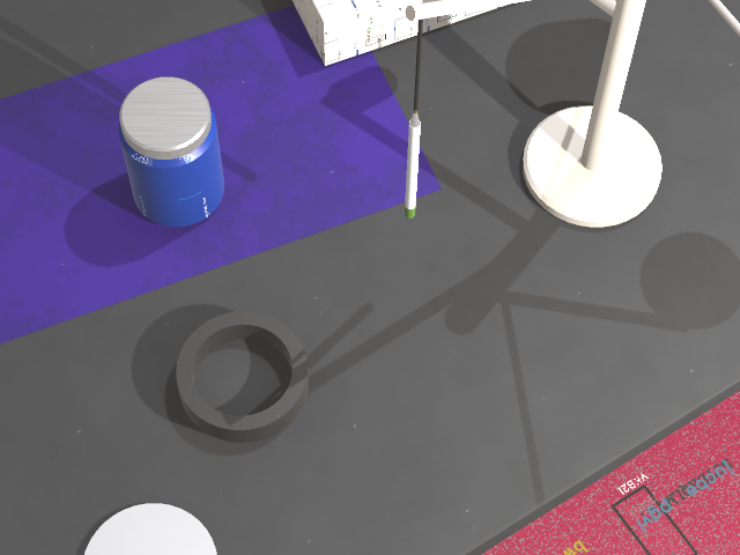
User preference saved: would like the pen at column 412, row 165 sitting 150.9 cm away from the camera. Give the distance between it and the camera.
112.1 cm.

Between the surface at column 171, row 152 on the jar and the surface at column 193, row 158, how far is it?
2.2 cm.

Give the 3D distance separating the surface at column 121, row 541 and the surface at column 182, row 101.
33.2 cm.

